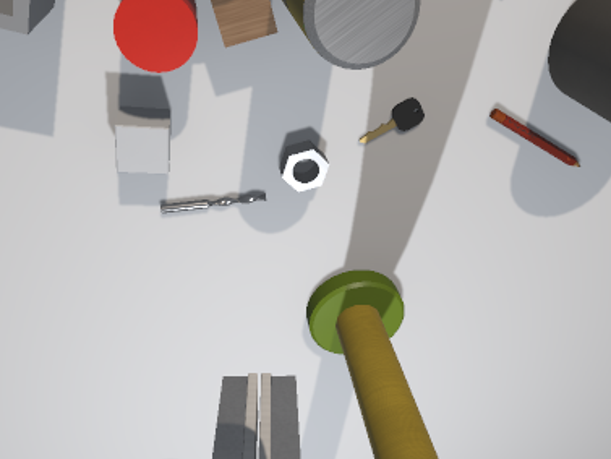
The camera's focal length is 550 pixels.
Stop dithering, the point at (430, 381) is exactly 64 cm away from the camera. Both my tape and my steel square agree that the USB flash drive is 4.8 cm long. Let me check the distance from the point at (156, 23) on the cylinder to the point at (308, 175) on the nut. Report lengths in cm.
17.8 cm
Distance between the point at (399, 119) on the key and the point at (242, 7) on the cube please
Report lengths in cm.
16.1 cm
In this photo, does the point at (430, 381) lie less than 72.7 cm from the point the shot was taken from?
Yes
